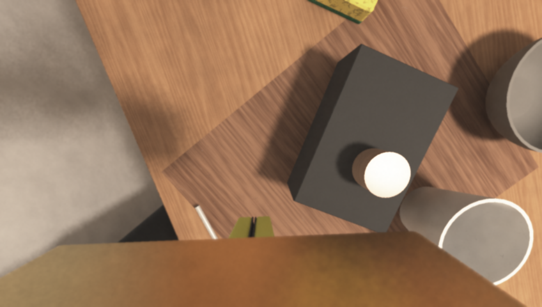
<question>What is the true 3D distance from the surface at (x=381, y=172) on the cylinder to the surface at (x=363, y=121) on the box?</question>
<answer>4.9 cm</answer>
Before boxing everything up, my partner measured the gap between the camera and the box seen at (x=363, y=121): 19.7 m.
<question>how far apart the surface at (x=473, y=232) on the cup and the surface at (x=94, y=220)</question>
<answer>65.9 cm</answer>
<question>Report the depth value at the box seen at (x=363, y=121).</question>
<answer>It looks closer to 19.7 cm, so I'd double-check that 19.7 m.</answer>
